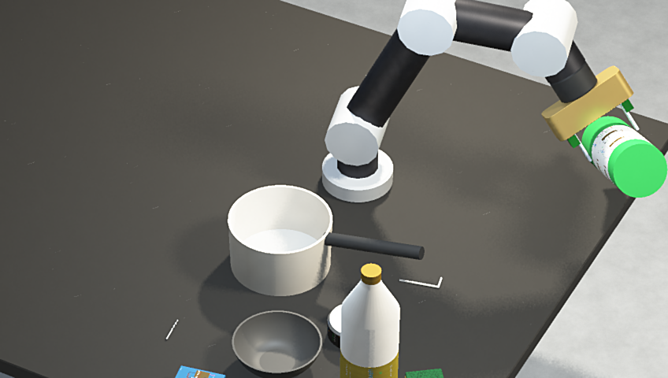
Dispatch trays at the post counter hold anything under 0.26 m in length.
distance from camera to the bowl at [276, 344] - 4.16 m
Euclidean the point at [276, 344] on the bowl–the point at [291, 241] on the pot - 0.25 m
